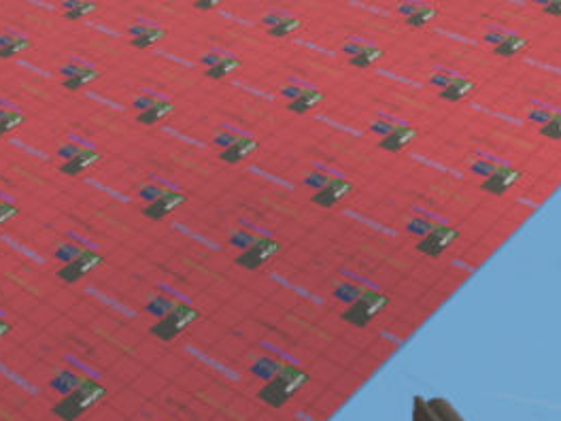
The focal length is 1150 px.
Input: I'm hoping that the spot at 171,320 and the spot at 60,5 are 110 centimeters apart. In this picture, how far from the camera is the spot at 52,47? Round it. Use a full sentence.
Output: The spot at 52,47 is at a depth of 193 centimeters.
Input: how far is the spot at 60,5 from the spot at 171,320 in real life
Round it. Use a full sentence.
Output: A straight line from the spot at 171,320 to the spot at 60,5 would be 85 centimeters long.
